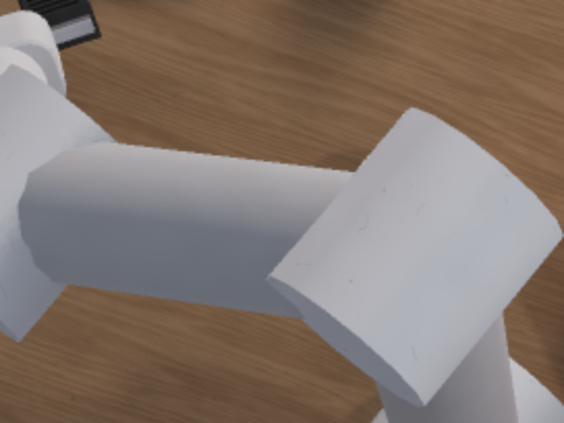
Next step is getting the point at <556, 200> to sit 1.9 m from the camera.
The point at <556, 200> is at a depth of 2.2 m.
